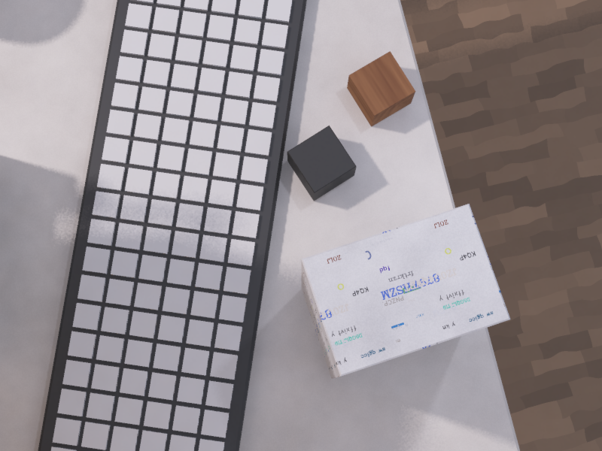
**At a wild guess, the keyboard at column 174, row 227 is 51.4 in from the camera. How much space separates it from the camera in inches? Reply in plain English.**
29.6 in.

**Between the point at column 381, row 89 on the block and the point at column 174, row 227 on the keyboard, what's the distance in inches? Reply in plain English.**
It comes to 6.6 in.

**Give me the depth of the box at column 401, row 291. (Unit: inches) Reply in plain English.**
About 22.8 in from the camera.

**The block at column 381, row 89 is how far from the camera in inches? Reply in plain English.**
It's 29.4 in away.

